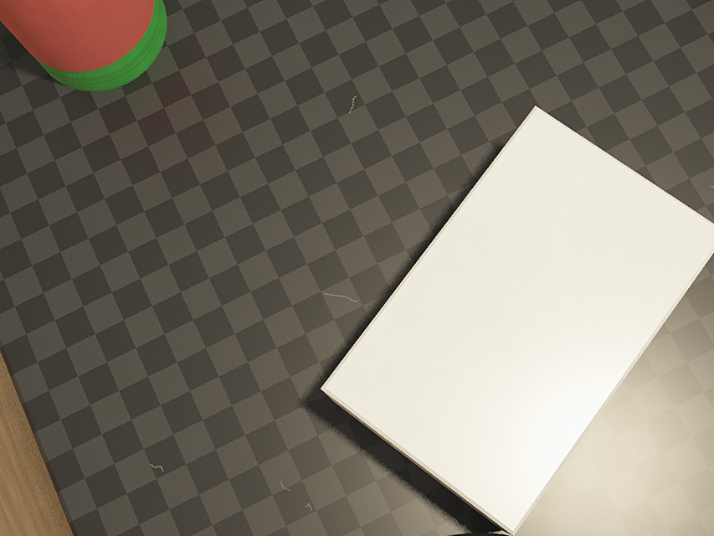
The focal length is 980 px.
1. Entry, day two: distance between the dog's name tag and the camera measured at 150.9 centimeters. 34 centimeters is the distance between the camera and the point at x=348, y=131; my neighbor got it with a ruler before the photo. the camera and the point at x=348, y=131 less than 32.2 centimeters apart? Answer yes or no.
No
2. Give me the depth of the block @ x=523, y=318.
~27.7 centimeters
